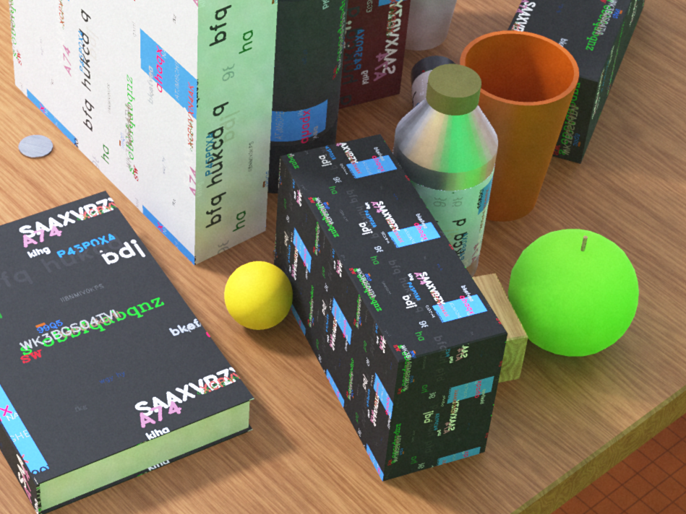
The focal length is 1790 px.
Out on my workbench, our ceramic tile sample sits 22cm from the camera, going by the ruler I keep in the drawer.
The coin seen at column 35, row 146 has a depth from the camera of 115cm.
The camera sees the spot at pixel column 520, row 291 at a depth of 102cm.
